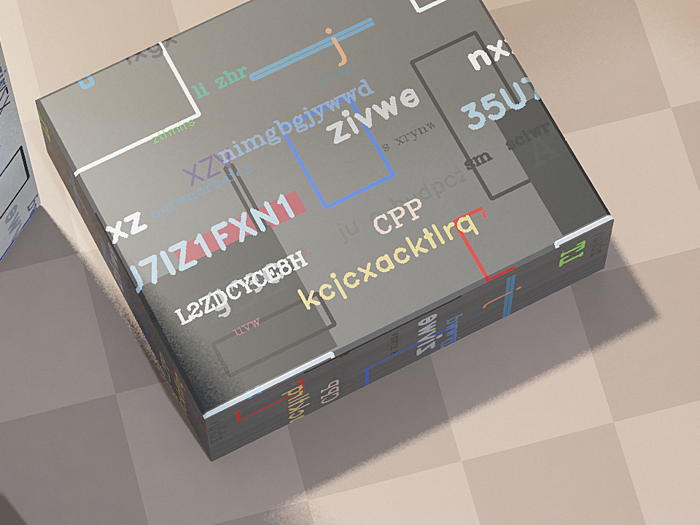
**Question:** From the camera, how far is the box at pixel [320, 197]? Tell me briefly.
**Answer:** 55.4 centimetres from the camera.

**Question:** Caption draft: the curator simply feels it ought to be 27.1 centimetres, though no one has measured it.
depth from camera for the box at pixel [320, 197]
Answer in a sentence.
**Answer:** It's about 55.4 centimetres away.

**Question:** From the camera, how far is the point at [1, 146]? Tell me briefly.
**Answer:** About 54.3 centimetres from the camera.

